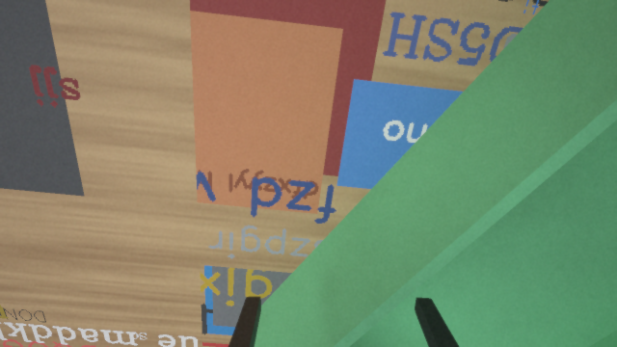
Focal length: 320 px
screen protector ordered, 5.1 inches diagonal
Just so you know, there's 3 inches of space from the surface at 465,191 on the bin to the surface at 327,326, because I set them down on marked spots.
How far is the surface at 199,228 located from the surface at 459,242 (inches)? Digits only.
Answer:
5.4
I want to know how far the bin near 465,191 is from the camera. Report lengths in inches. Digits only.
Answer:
4.3
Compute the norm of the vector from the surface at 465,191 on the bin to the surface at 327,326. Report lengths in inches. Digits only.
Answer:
3
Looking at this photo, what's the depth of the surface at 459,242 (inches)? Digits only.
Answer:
4
